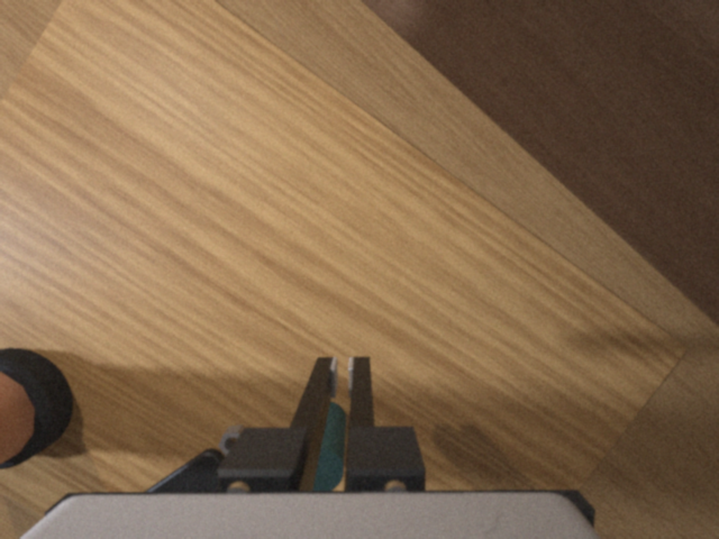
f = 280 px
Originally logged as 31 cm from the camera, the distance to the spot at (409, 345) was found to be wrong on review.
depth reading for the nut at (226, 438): 22.4 cm
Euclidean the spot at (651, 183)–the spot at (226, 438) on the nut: 154.7 cm
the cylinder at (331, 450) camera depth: 17.9 cm
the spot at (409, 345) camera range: 23.2 cm
